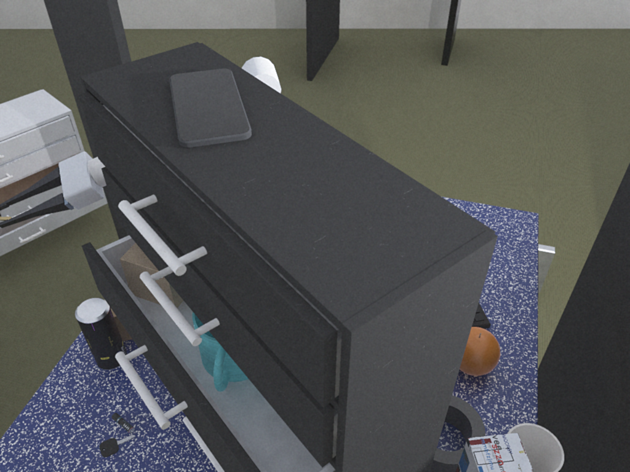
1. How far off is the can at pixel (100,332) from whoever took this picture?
Approx. 91.2 centimetres.
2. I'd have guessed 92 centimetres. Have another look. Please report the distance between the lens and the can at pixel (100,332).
Approx. 91.2 centimetres.
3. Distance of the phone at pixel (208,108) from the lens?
Approx. 59 centimetres.
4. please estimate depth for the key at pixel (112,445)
Approx. 87.5 centimetres.
